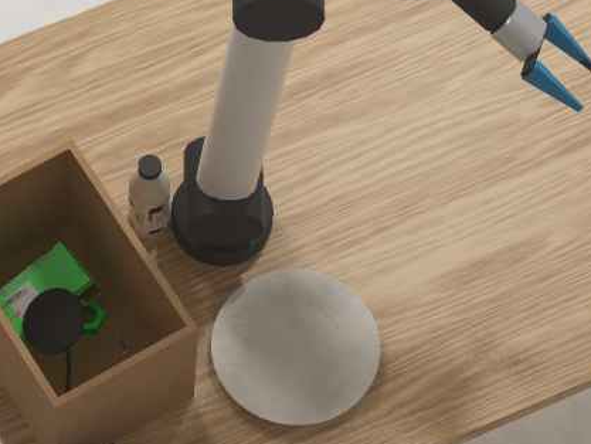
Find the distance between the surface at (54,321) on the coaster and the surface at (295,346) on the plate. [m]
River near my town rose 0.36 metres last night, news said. Just about 0.32 meters.
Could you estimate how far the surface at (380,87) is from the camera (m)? The camera is 3.76 meters from the surface at (380,87).
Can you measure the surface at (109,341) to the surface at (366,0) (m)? Estimated: 0.62 meters.
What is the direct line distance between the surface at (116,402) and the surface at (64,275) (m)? Estimated: 0.2 meters.
